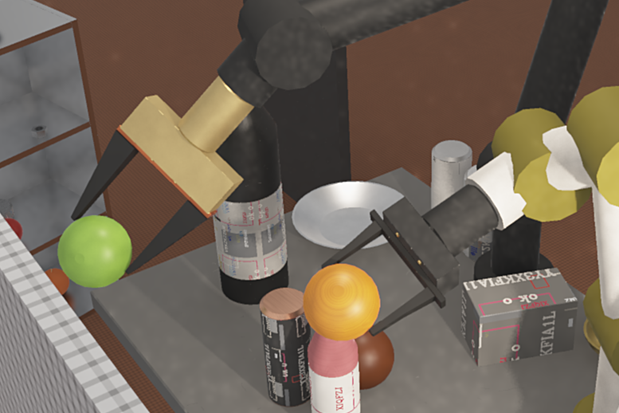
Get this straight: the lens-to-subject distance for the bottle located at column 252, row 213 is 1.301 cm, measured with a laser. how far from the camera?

1.301 cm can't be right. It looks like about 1.301 meters.

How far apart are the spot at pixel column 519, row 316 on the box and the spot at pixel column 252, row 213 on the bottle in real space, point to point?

0.338 meters

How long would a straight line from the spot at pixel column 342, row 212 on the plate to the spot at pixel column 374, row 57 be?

2.575 meters

